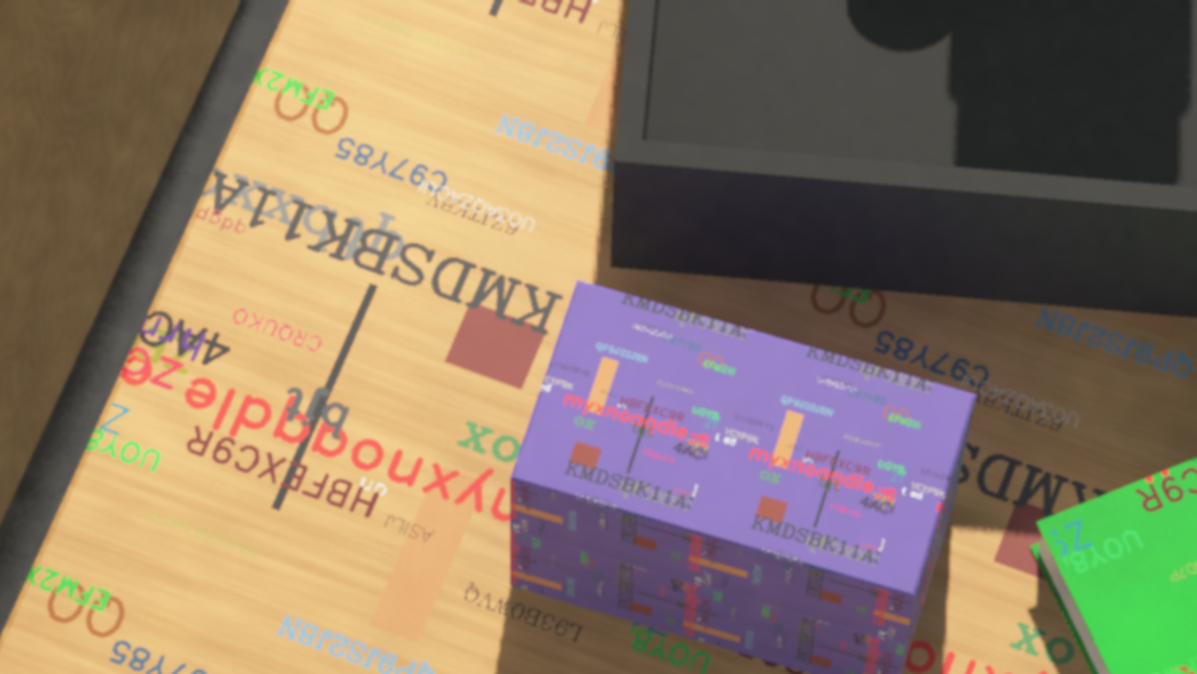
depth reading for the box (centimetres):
147
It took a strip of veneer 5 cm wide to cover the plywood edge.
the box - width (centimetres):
12
